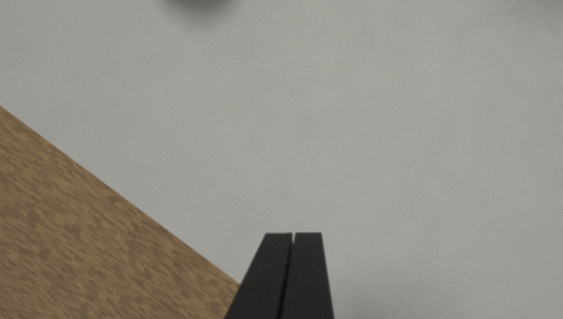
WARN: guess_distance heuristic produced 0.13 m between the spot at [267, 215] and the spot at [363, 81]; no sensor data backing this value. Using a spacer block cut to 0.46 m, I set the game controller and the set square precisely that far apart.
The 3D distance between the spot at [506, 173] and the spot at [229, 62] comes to 0.16 m.
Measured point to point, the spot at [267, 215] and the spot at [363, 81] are 0.104 m apart.
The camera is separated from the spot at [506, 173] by 0.229 m.
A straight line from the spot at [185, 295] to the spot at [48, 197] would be 0.505 m long.
